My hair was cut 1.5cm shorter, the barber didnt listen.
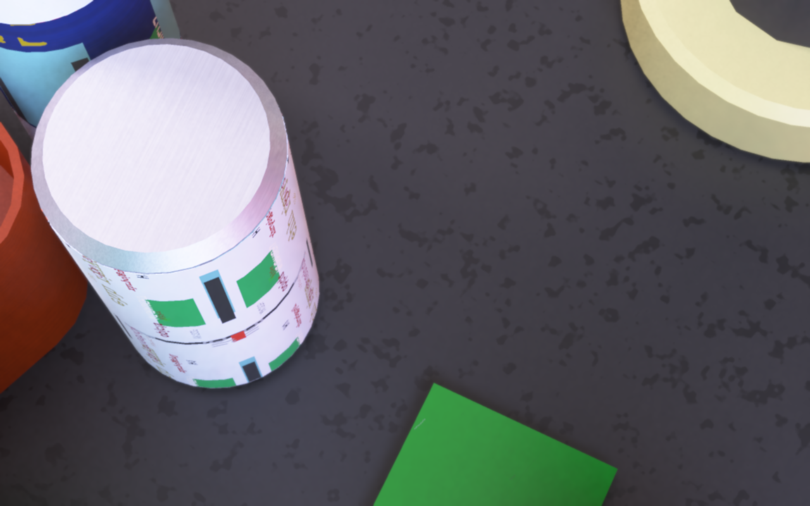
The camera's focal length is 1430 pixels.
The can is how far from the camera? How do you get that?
True span ≈ 6.6 cm
Endpoints: (89, 279), (288, 142)
Span in pixels = √((288 − 89)² + (279 − 142)²) = 242 px
Depth = focal length × true span / span in pixels = 1430 × 6.6 / 242 = 39.0 cm
